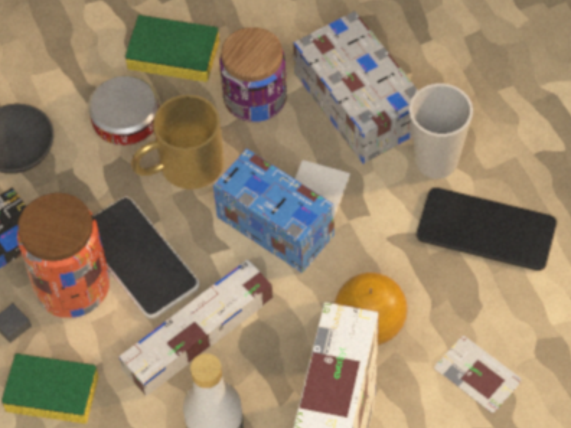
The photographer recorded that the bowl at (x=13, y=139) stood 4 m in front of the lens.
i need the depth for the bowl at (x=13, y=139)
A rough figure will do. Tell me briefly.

The depth of the bowl at (x=13, y=139) is 4 m.

